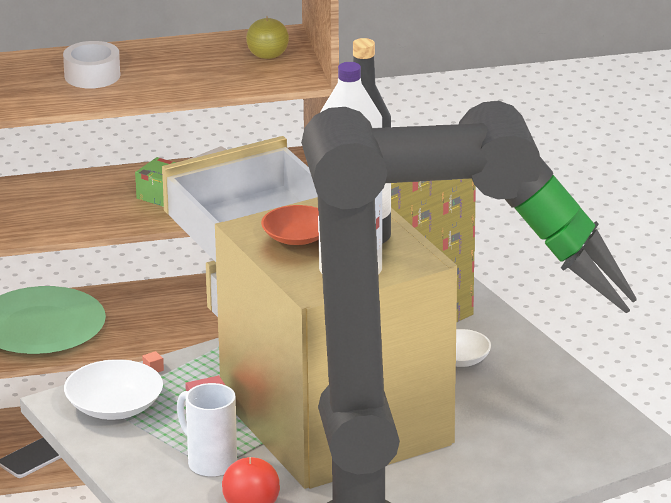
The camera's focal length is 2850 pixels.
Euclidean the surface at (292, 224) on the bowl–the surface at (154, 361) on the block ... 0.36 m
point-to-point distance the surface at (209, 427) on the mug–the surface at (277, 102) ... 3.13 m
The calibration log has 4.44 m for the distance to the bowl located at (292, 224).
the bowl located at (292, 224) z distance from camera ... 4.44 m
